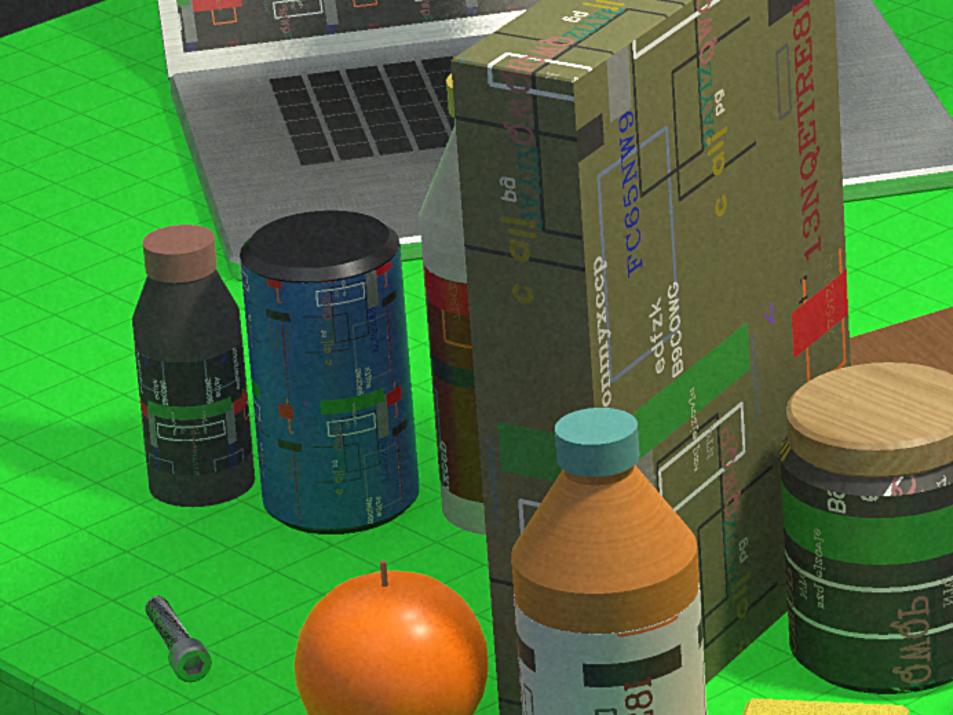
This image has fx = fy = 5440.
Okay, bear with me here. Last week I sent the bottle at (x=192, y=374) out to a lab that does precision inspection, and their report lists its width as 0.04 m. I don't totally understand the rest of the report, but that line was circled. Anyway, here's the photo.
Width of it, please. 0.04 m
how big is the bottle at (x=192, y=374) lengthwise 0.11 m
